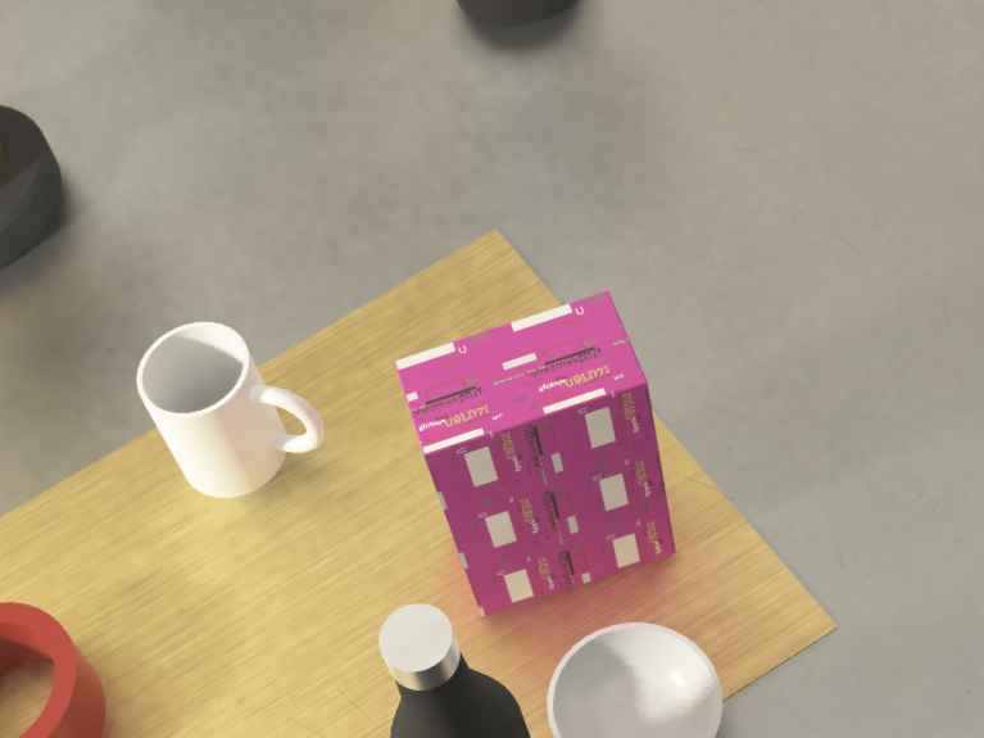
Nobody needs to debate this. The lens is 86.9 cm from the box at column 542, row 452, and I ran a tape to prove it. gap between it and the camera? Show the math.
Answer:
Distance: about 86.9 cm, as given
Answer: 86.9 cm
